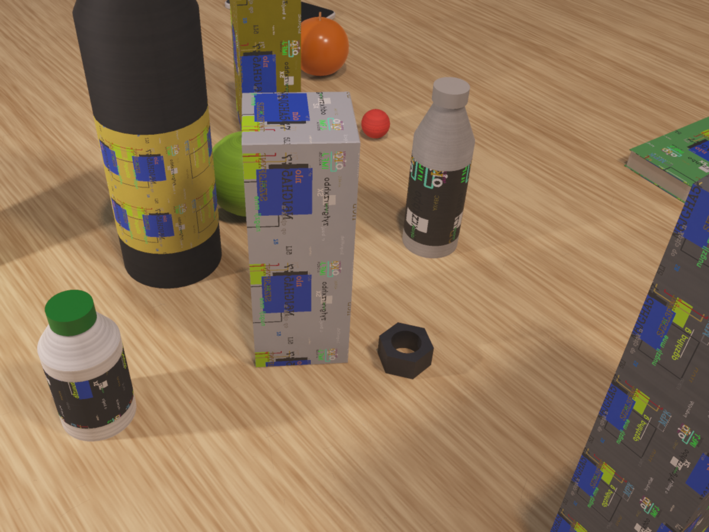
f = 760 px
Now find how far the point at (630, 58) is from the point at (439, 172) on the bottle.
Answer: 21.7 in.
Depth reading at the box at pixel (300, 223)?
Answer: 20 in.
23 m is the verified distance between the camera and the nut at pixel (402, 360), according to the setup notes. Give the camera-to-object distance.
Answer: I think there's been a mix-up: it looks like 23 in, not 23 m.
